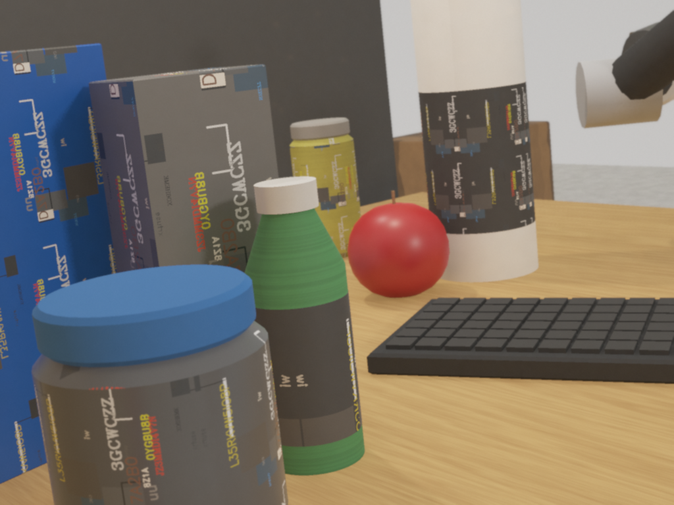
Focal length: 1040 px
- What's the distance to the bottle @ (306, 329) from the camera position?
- Approx. 490 mm.
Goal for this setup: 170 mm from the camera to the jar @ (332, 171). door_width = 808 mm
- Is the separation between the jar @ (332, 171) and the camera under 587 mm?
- No.
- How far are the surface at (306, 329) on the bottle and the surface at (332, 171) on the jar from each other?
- Approx. 495 mm.
